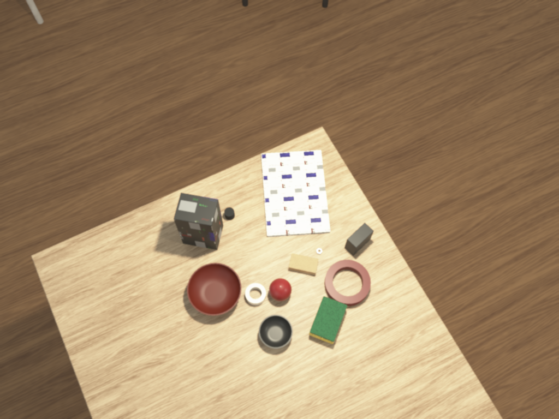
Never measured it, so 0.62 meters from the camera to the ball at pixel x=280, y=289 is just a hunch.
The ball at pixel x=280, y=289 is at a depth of 1.52 meters.
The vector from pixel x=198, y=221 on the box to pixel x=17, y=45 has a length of 1.91 meters.
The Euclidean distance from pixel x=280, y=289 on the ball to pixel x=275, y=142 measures 1.27 meters.
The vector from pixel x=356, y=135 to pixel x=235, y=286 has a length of 1.34 meters.
